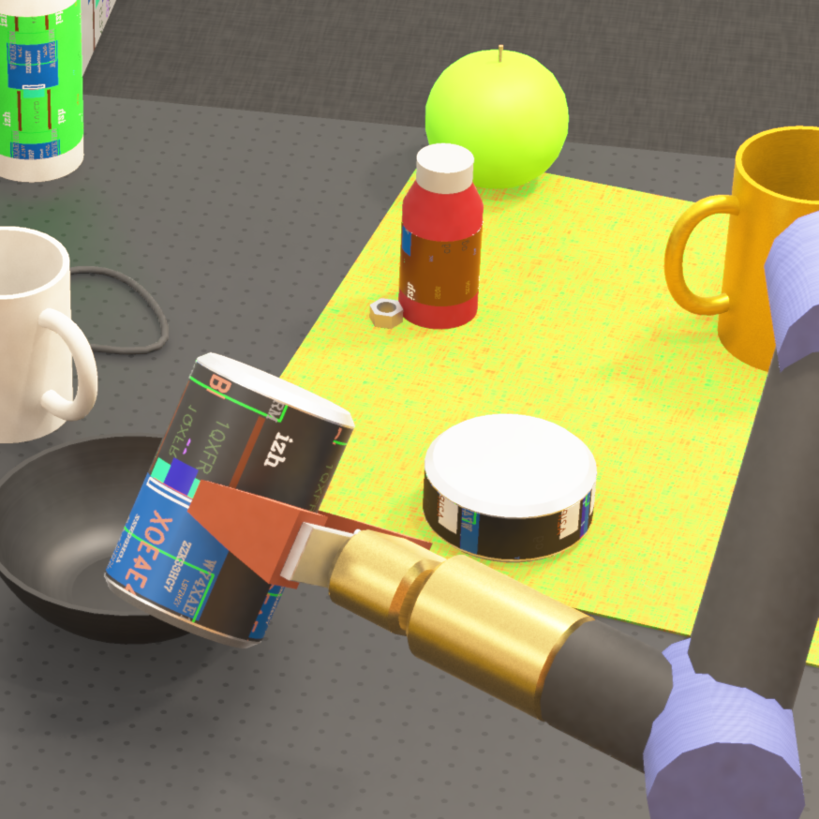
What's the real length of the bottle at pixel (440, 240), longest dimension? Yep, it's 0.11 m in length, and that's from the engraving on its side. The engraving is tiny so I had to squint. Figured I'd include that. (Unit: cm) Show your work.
True size ~ 11.0 cm (your figure)
There's nothing to calculate: the length is 11.0 cm.
